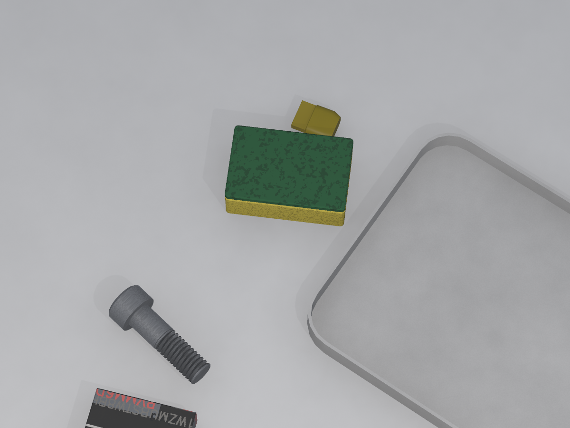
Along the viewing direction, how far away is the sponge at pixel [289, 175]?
1.43 m
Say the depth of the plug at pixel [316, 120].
1.47 m
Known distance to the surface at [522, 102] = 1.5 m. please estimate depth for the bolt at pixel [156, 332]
1.4 m
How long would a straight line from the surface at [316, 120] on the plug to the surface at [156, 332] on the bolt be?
0.21 m
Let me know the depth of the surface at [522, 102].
1.5 m
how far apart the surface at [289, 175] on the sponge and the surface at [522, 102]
0.2 m
